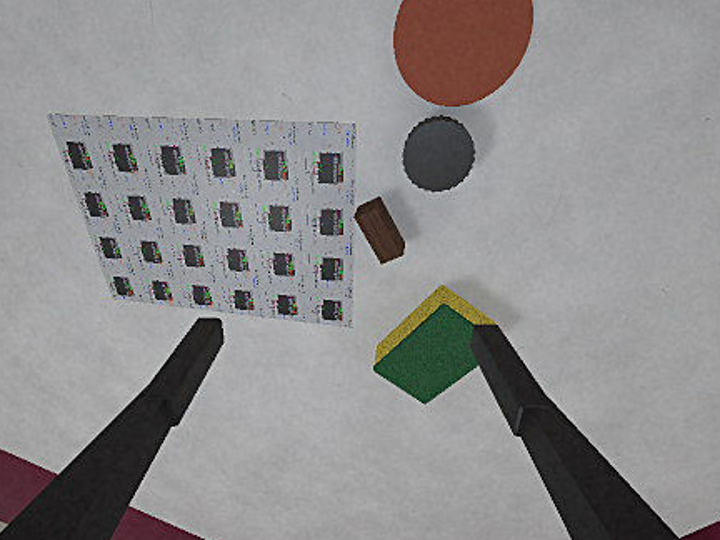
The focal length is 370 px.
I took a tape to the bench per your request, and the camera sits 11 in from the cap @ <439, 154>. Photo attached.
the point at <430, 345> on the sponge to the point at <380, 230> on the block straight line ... 4.8 in
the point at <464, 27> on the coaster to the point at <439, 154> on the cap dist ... 3.3 in
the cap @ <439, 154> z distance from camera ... 11 in
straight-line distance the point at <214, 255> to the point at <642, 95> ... 15.1 in
